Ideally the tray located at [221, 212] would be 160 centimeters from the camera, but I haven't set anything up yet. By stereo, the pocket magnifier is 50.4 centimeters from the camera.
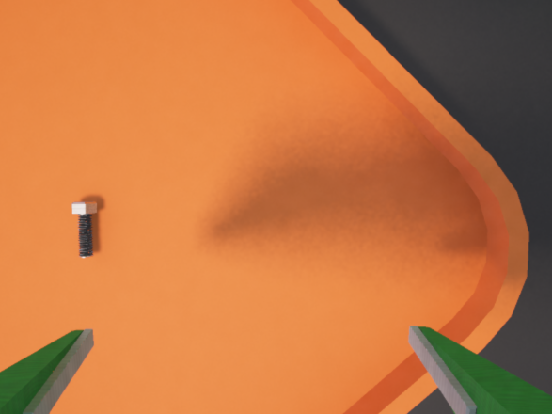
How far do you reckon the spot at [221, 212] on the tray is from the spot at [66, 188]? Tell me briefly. Looks like 6.8 centimeters.
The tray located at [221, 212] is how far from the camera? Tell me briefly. 19.4 centimeters.
